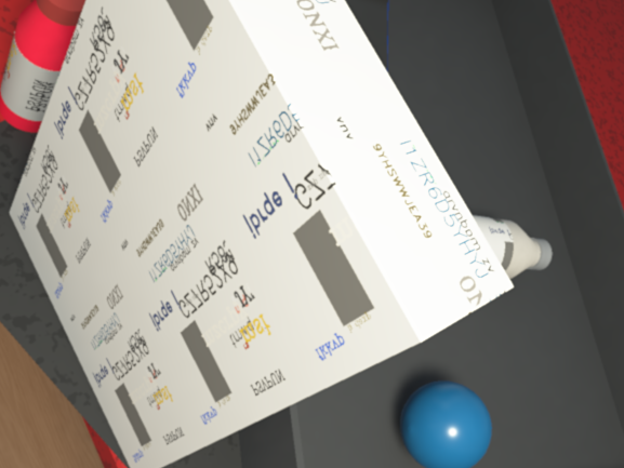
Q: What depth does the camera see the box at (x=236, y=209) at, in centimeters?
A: ~26.3 centimeters
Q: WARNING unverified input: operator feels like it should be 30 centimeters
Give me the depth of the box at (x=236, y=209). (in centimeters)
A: ~26.3 centimeters
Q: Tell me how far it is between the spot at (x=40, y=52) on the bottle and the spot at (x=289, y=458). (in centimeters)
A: ~28.5 centimeters
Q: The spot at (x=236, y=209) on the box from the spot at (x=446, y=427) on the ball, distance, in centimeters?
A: ~29.5 centimeters
